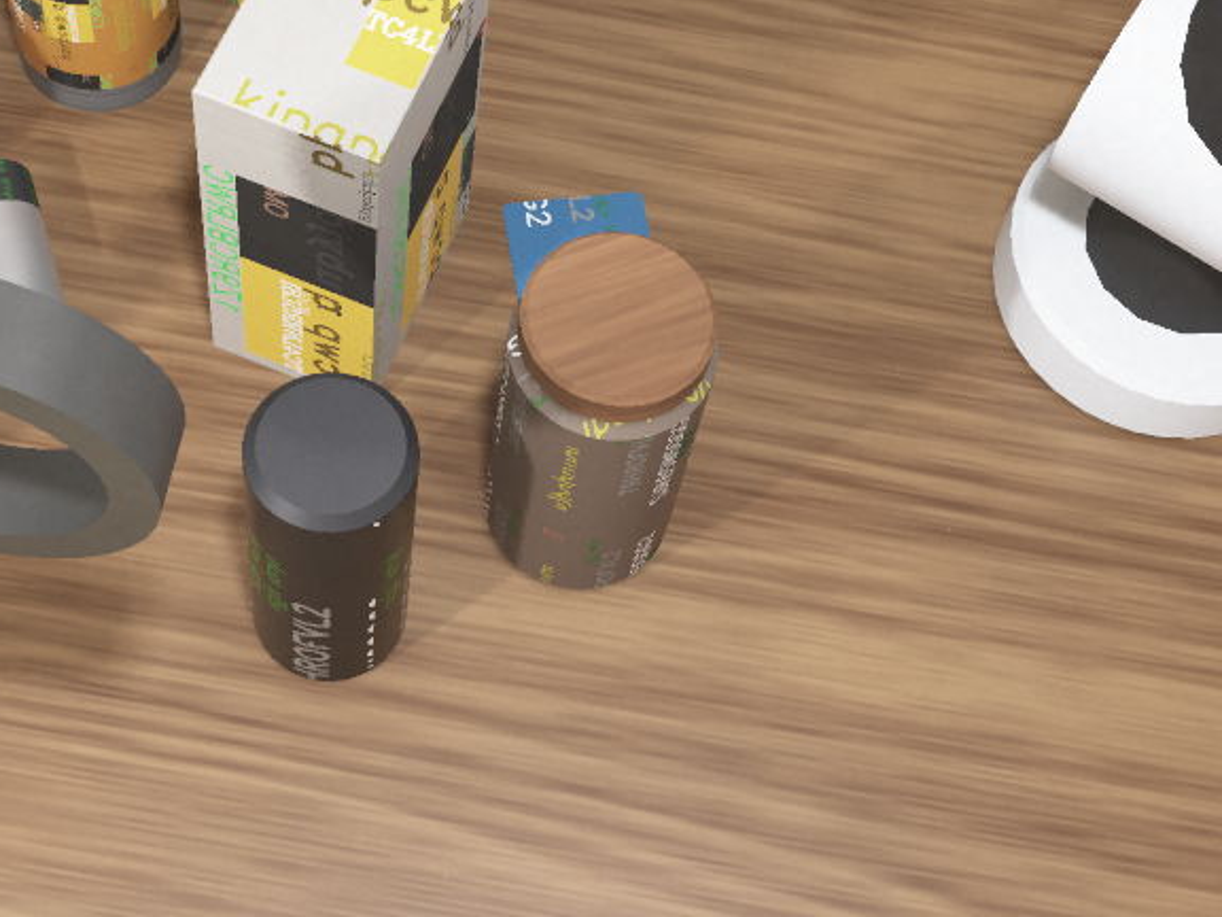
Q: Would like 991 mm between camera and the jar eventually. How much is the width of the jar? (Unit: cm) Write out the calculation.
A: Depth: about 75.7 cm
Edge pixels: (498, 396), (698, 424)
Span in pixels = sqrt((698 - 498)^2 + (424 - 396)^2) = 202 px
Focal length: about 2420 px
Actual span = depth * span in pixels / focal length = 75.7 * 202 / 2420 = 6.3 cm
